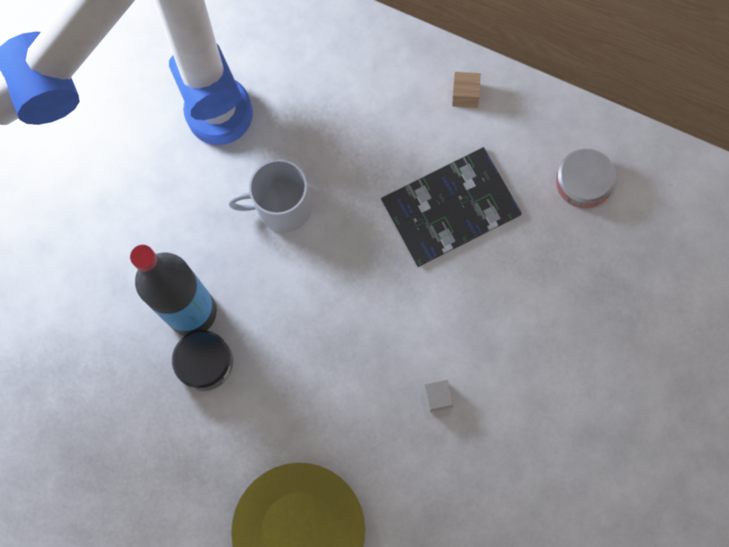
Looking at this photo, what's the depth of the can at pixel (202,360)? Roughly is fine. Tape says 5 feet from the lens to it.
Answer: 5 feet
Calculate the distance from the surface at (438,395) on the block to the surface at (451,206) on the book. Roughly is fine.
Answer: 1 foot
